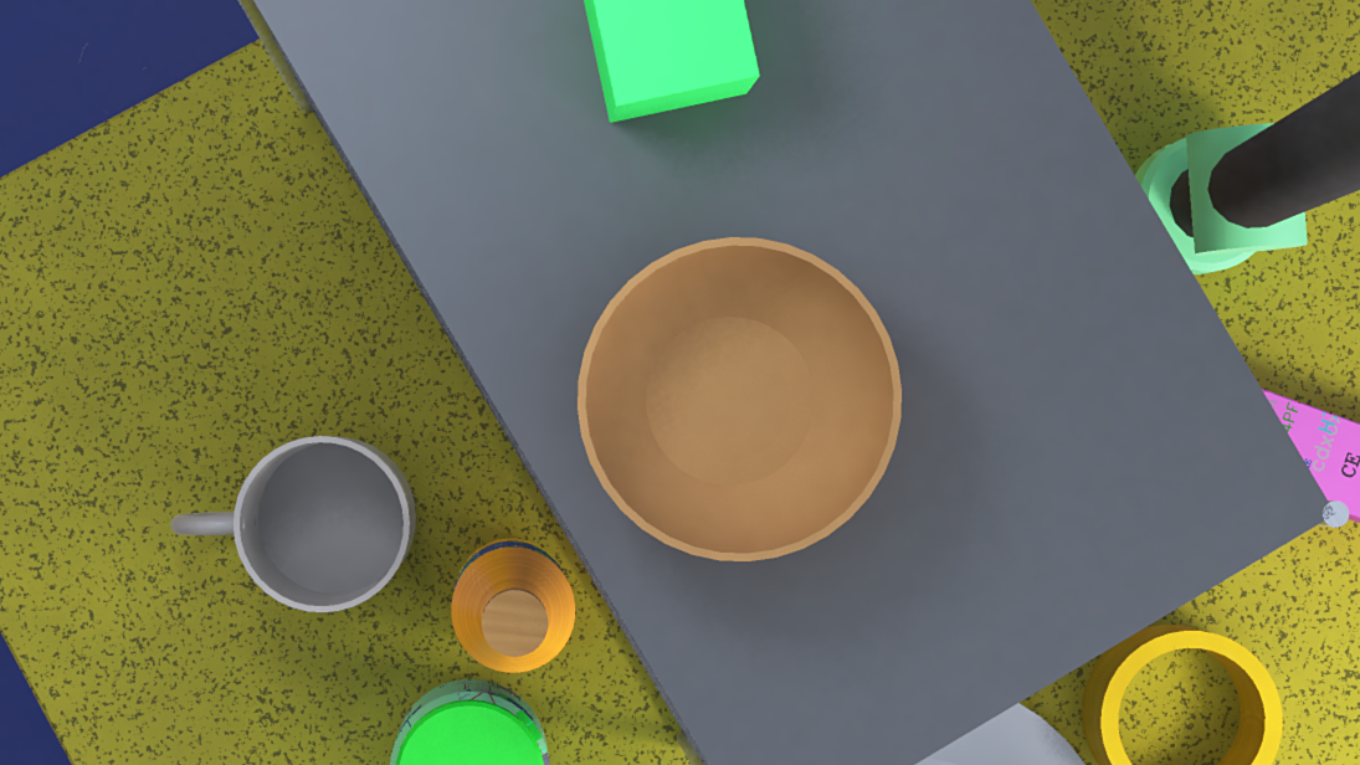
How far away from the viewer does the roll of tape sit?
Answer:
About 145.4 cm
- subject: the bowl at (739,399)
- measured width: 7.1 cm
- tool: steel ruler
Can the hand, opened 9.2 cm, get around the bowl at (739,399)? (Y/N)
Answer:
Y
